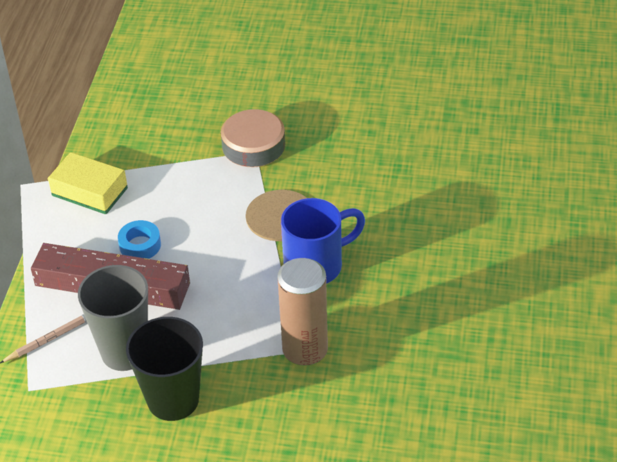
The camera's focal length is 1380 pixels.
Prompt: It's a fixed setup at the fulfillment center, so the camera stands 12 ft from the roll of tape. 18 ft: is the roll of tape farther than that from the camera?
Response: nope

